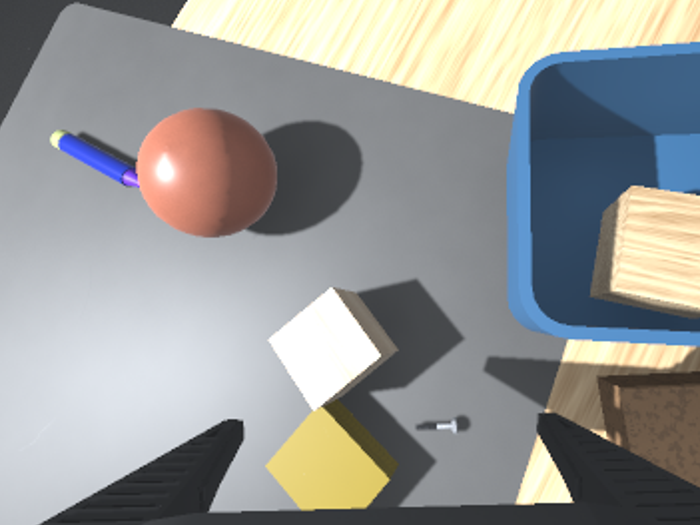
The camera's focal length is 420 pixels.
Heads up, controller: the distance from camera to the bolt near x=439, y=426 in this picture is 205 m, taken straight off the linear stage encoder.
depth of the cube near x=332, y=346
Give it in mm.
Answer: Around 193 mm
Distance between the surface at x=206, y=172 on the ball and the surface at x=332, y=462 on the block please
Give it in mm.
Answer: Around 143 mm
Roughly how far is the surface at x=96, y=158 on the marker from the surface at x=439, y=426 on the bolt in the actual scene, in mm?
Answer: Around 258 mm
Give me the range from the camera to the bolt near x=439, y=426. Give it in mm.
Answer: Roughly 205 mm. The 205 m figure must have the wrong number or unit.
